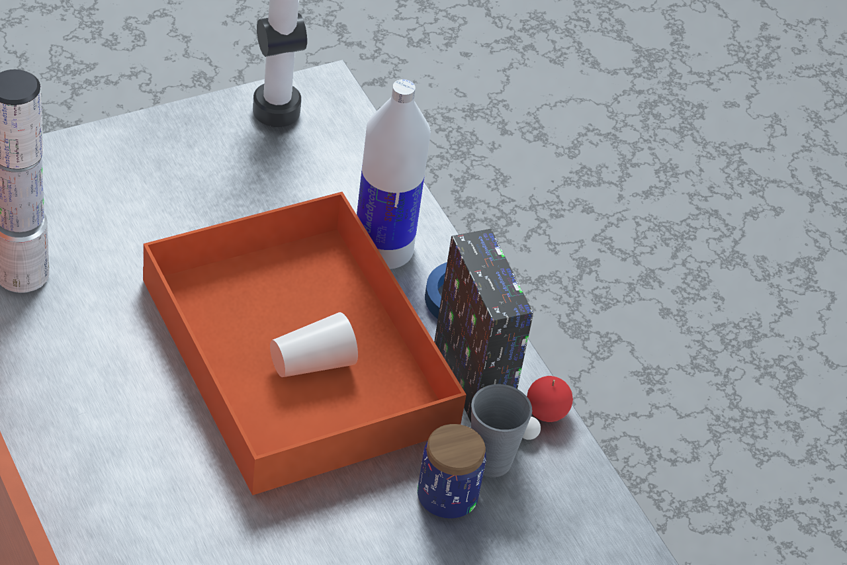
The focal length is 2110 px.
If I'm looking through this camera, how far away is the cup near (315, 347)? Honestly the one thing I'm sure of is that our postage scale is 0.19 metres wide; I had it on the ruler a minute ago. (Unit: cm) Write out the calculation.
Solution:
True size ≈ 6.2 cm
Edges: (306, 326), (320, 370)
Size in pixels = sqrt((320 - 306)^2 + (370 - 326)^2) = 46 px
Depth = focal length * true size / size in pixels = 2110 * 6.2 / 46 = 284.4 cm
